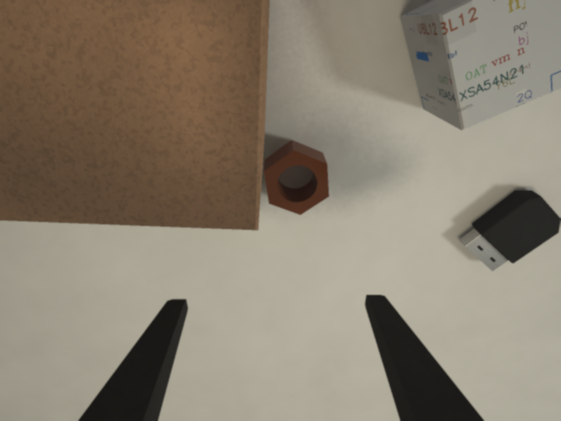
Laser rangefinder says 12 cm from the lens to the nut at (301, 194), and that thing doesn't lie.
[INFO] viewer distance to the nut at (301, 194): 12 cm
